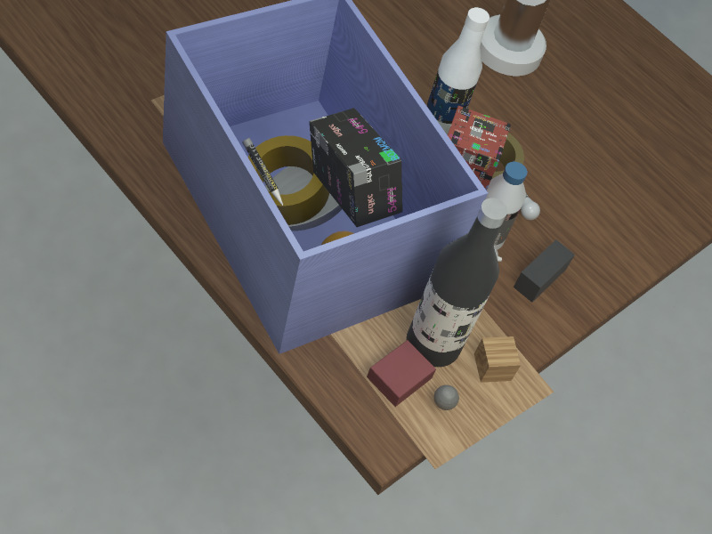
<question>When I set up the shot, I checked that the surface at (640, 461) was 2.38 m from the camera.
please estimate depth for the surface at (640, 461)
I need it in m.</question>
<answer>2.38 m, going by the figure you gave.</answer>
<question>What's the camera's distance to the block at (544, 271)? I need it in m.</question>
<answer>It's 1.51 m away.</answer>
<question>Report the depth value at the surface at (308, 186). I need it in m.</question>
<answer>That's 1.4 m.</answer>
